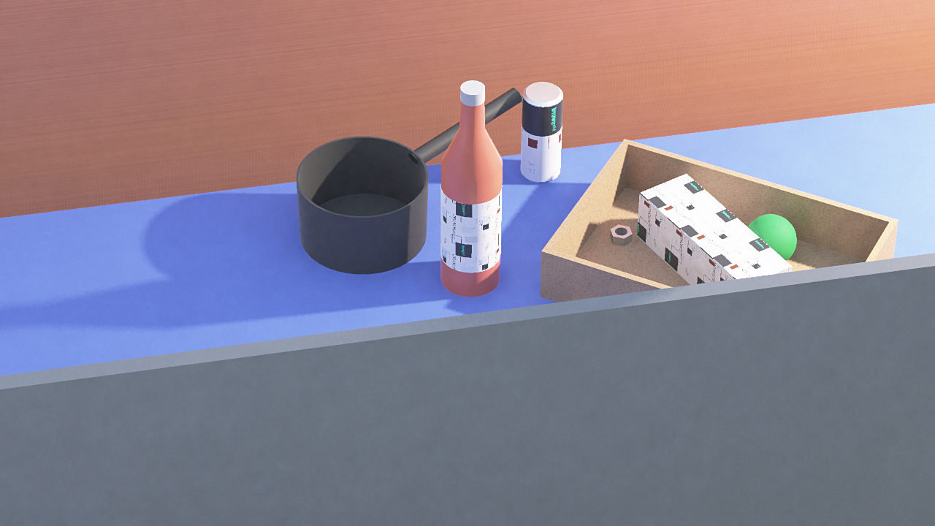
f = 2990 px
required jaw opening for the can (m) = 0.05
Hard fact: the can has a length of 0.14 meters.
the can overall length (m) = 0.14
